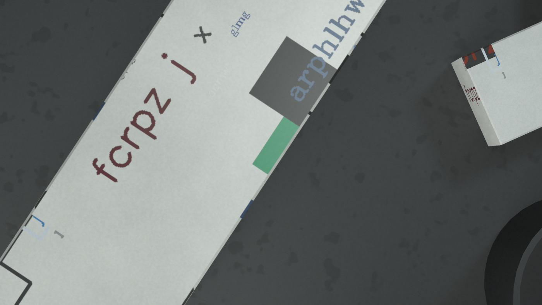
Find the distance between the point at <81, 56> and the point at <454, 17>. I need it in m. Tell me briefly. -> From the point at <81, 56> to the point at <454, 17> it is 0.196 m.
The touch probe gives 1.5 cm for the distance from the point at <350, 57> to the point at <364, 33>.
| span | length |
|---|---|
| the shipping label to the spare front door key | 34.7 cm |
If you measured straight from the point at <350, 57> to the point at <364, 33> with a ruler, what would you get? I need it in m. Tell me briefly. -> Measured point to point, the point at <350, 57> and the point at <364, 33> are 0.015 m apart.
